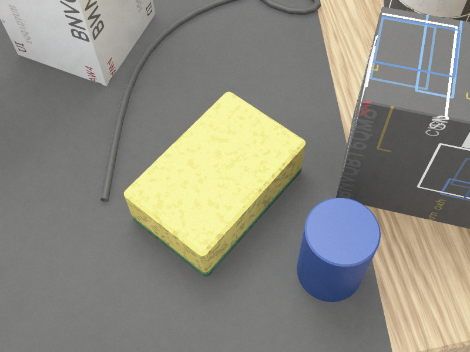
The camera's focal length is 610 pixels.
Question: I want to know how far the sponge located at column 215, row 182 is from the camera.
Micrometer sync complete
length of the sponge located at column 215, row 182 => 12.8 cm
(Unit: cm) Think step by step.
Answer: Physical span = 12.8 cm (from the question)
Edges: (160, 241), (269, 117)
Span in pixels = √((269 - 160)² + (241 - 117)²) = 165 px
Distance from the camera = focal length × physical span / span in pixels = 610 × 12.8 / 165 = 47.3 cm
